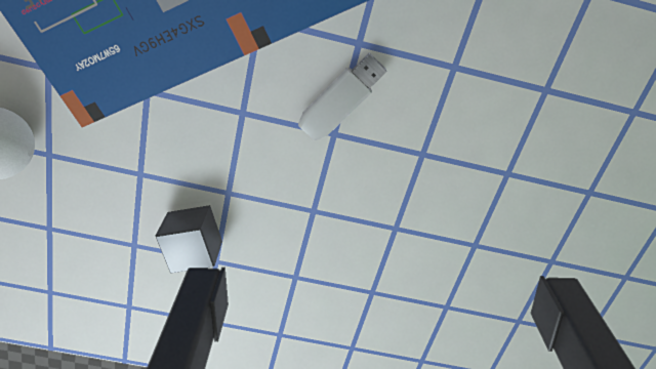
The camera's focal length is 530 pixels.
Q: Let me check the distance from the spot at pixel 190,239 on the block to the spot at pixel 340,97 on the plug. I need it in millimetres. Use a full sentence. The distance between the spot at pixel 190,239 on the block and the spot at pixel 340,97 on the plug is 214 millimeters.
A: Measured in 3D, the distance from the spot at pixel 190,239 on the block to the spot at pixel 340,97 on the plug is 214 millimeters.
